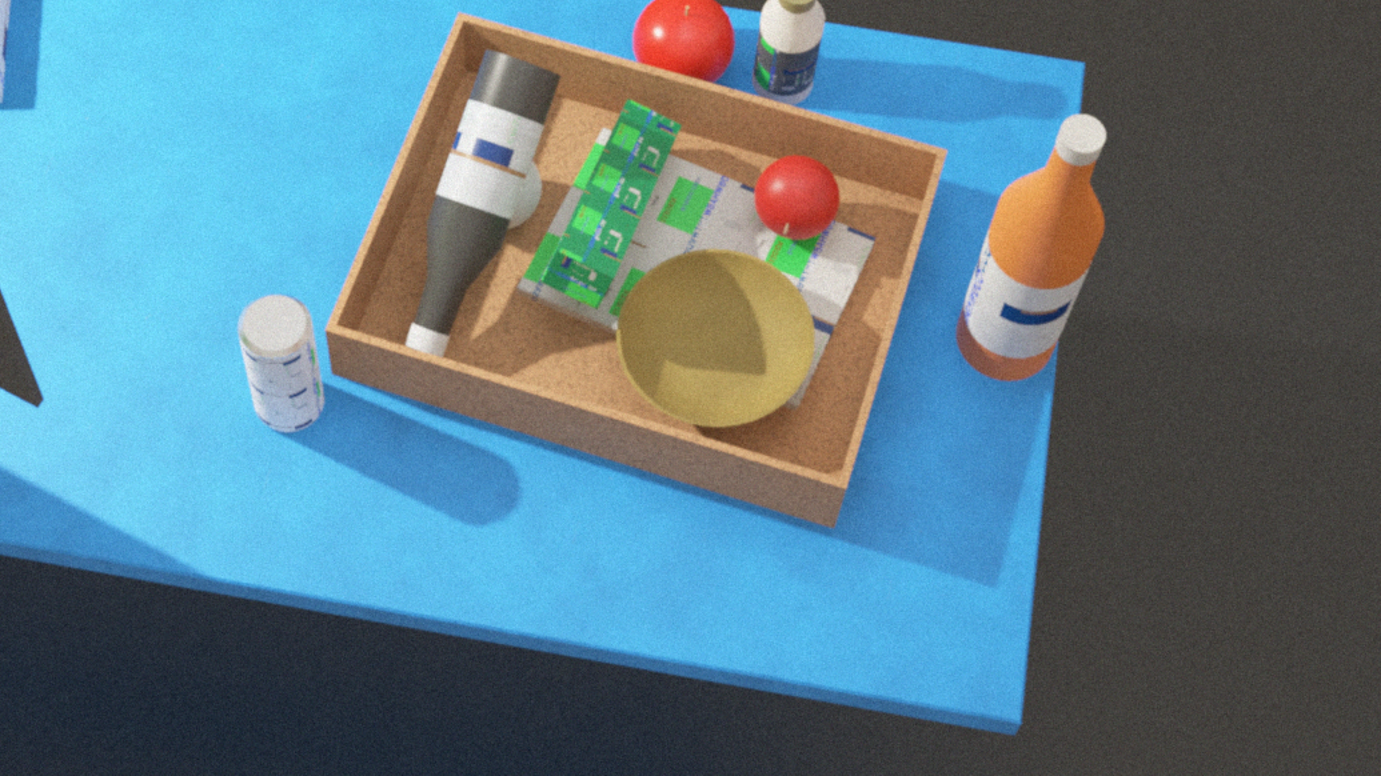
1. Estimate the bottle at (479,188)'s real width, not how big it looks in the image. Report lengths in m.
0.06 m
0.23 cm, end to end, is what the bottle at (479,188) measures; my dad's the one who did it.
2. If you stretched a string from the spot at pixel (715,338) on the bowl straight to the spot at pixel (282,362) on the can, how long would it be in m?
0.34 m
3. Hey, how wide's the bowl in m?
0.15 m
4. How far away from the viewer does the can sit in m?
1.77 m
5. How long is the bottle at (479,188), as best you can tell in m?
I think there's been a mix-up: it looks like 0.23 m, not 0.23 cm.
